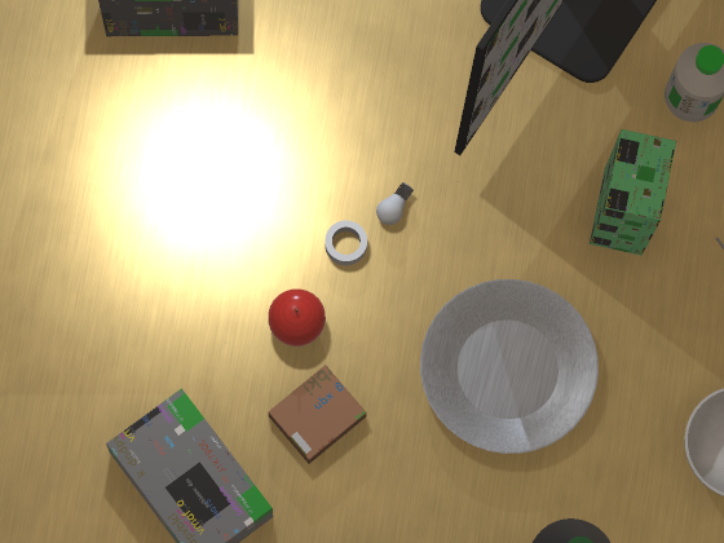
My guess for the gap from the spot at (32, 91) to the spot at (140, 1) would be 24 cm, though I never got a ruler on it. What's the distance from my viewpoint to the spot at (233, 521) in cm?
264

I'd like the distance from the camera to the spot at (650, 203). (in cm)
265

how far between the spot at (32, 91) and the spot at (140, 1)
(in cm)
18

